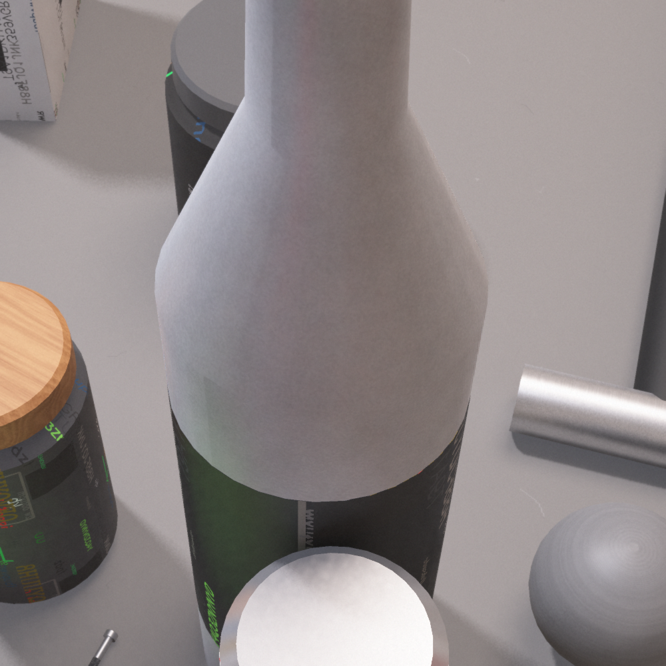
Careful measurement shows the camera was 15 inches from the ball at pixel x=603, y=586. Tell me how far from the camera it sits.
15 inches

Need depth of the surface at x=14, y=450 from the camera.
14 inches

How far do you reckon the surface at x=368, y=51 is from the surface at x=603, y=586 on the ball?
9 inches

